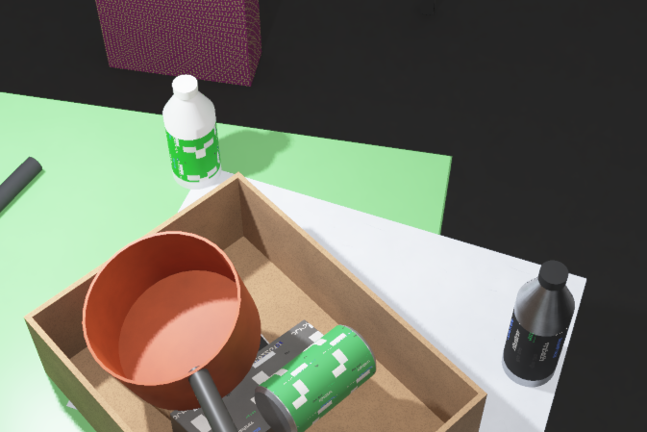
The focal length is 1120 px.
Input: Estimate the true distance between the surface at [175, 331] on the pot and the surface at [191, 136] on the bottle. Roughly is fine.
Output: 0.27 meters
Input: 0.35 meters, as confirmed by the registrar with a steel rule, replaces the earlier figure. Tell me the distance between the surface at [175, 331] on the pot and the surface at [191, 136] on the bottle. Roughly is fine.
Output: 0.35 meters
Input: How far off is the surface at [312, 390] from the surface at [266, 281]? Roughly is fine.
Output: 0.34 meters
